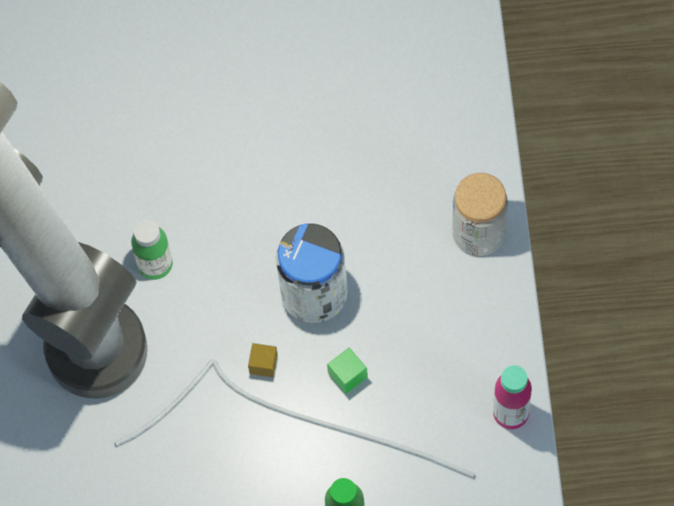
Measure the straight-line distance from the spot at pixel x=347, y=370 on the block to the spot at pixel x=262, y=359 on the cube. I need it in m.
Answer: 0.1 m
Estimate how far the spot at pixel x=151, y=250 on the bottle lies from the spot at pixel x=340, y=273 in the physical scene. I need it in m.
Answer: 0.23 m
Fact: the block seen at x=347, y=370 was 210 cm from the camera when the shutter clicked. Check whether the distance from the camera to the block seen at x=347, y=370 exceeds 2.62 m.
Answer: No
